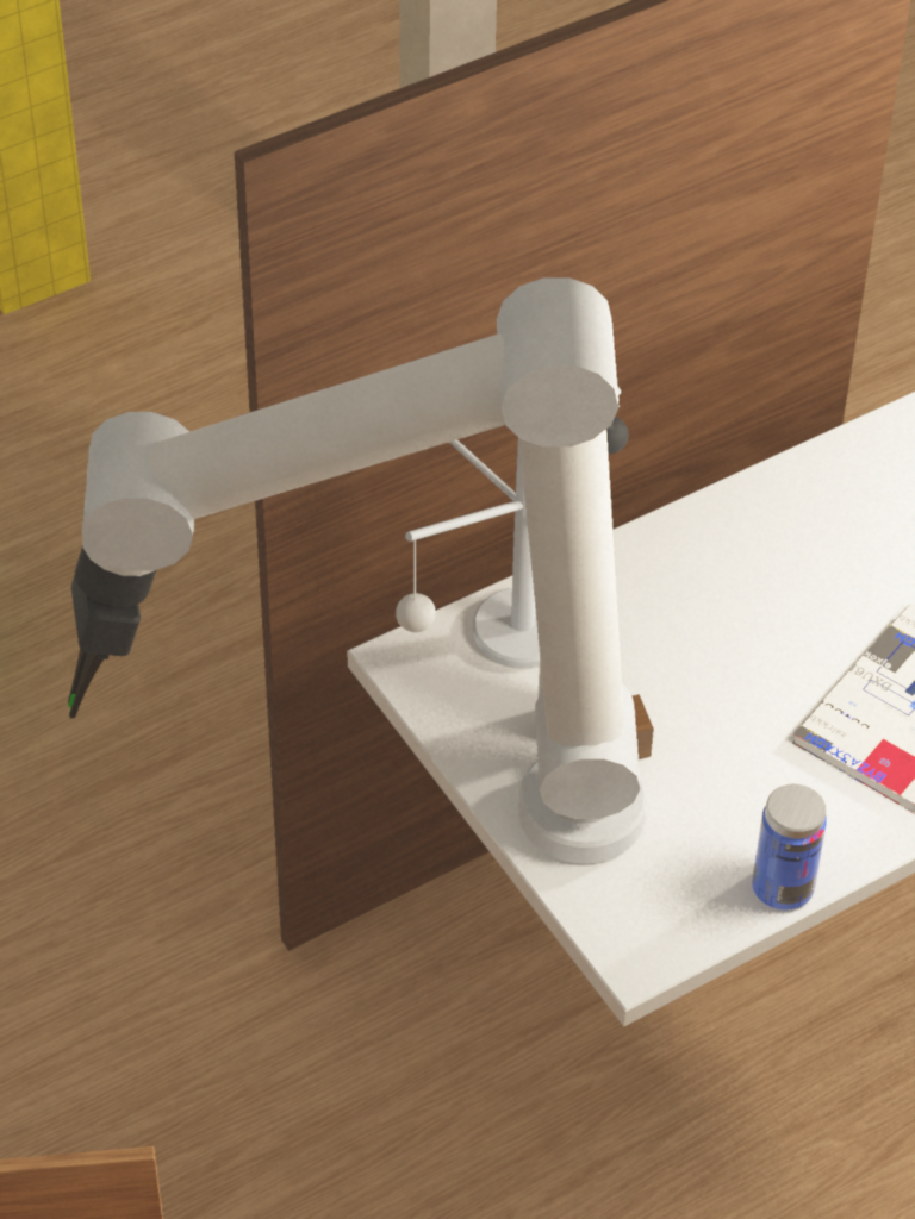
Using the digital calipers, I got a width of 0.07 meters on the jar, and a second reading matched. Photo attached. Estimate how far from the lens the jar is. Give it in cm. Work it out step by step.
Real span = 7.0 cm (your figure)
Edges: (758, 842), (821, 851)
Span in the image = √((821 − 758)² + (851 − 842)²) = 64 px
Focal length ≈ 2900 px
Depth = focal length × real span / span in the image = 2900 × 7.0 / 64 = 317.2 cm
